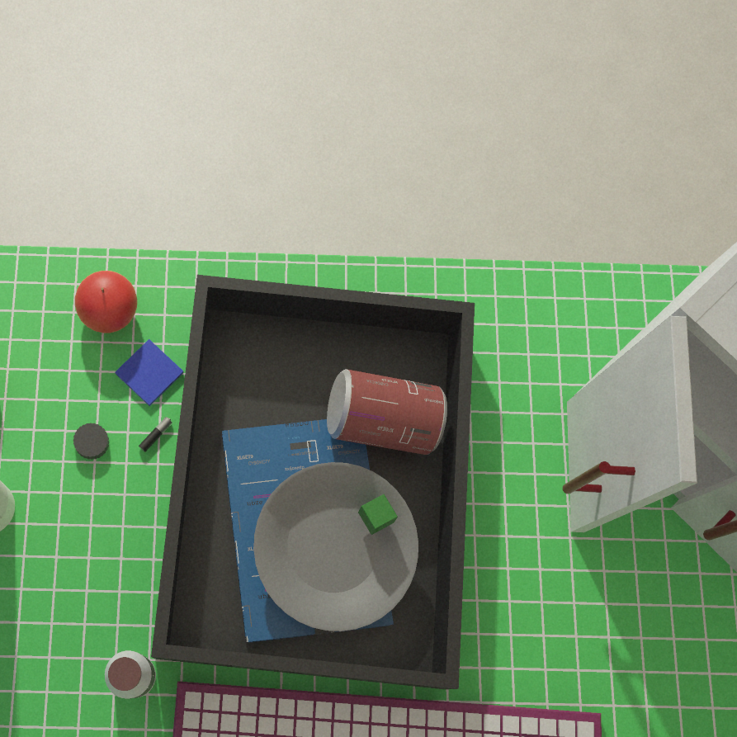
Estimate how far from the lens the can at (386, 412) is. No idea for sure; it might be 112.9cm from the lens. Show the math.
True size ≈ 12.2 cm
Endpoints: (328, 401), (444, 423)
Size in the image = √((444 − 328)² + (423 − 401)²) = 118 px
Focal length ≈ 1100 px
Distance = focal length × true size ÷ size in the image = 1100 × 12.2 ÷ 118 = 113.7 cm
